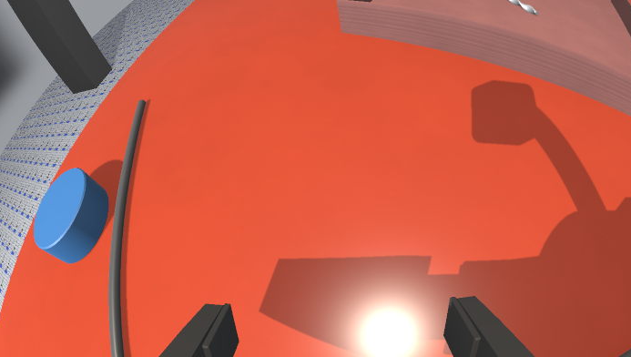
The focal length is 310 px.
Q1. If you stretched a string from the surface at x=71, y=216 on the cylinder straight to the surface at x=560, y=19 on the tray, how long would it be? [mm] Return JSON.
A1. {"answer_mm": 409}

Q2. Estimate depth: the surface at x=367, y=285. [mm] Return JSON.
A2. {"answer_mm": 117}

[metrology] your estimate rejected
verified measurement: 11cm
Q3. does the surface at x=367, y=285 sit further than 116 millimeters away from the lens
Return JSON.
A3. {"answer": false}

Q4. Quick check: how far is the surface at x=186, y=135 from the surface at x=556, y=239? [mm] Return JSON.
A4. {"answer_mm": 206}

